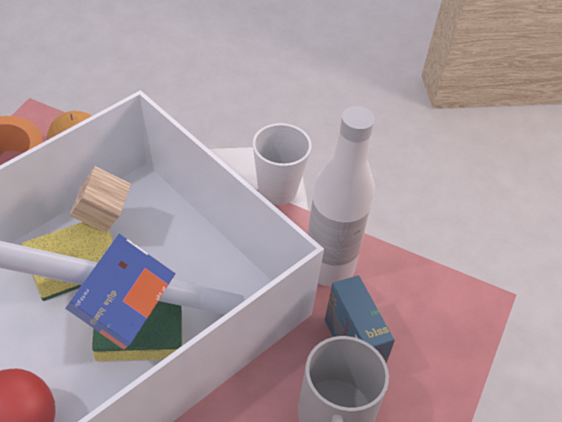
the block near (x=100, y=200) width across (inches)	1.9
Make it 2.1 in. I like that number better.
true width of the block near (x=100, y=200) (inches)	1.9
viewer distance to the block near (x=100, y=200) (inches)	32.4
